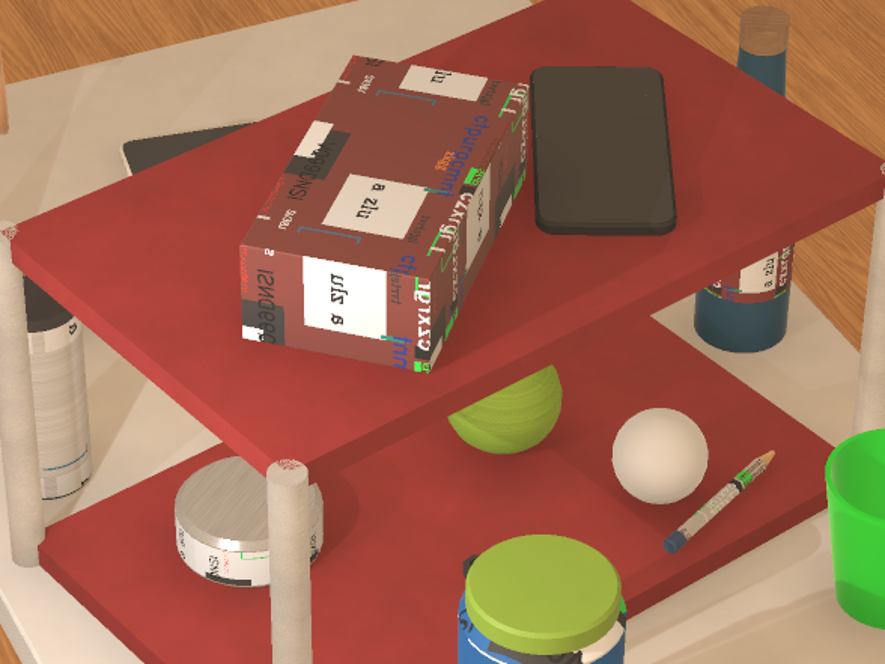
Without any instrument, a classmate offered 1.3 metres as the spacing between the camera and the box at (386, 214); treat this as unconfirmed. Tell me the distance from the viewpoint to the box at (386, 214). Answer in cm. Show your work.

Physical size ~ 11.3 cm
Opposite edges: (290, 164), (483, 259)
Apparent size = sqrt((483 - 290)**2 + (259 - 164)**2) = 215 px
Focal length ~ 3260 px
Depth = focal length * physical size / apparent size = 3260 * 11.3 / 215 = 171.3 cm
